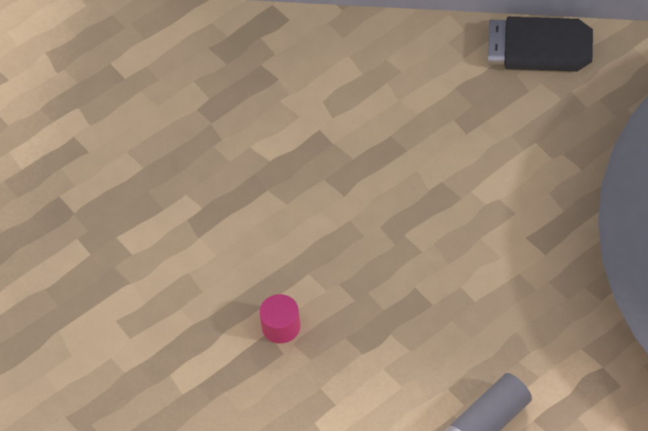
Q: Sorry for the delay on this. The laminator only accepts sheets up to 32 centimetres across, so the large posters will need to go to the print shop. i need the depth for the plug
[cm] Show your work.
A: True span: about 4.3 cm
Opposite edges: (489, 42), (592, 45)
Span in the image = sqrt((592 - 489)^2 + (45 - 42)^2) = 103 px
Focal length: about 2150 px
Distance = focal length * true span / span in the image = 2150 * 4.3 / 103 = 89.8 cm
